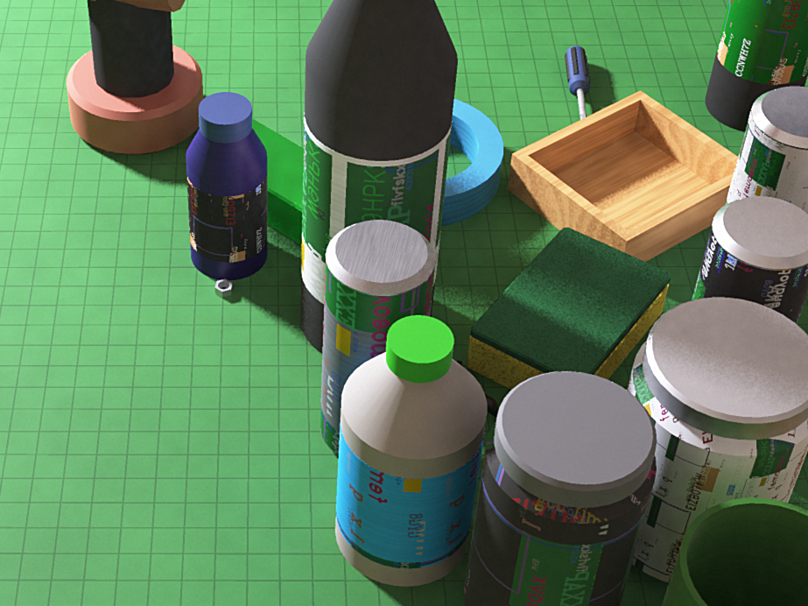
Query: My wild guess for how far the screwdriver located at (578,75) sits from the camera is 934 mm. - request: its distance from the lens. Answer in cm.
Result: 104.9 cm
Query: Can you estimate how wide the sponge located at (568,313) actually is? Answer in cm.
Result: 7.5 cm
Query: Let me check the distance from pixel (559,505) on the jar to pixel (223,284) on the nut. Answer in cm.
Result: 32.2 cm
